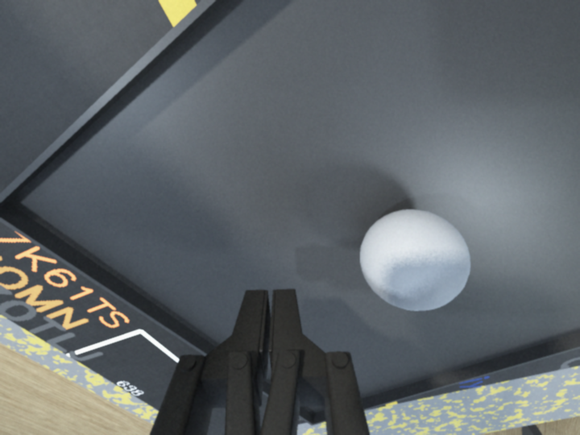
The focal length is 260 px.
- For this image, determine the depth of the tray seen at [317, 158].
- 10.4 centimeters
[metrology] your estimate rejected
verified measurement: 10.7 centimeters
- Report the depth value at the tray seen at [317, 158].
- 10.7 centimeters
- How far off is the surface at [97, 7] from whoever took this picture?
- 8.3 centimeters
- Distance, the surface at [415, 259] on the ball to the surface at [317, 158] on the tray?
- 5.3 centimeters
